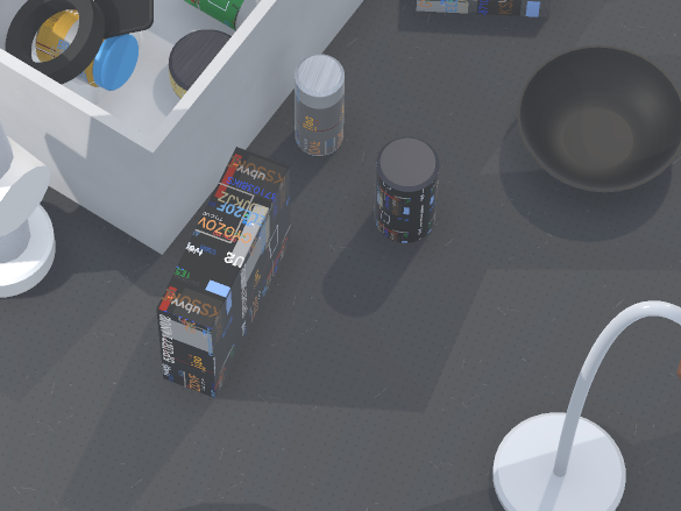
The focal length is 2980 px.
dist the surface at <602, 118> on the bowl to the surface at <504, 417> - 0.38 m
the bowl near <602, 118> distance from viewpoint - 3.27 m
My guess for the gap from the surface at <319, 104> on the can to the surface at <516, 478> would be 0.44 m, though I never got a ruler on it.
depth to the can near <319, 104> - 3.14 m
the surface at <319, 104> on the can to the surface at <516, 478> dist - 0.45 m
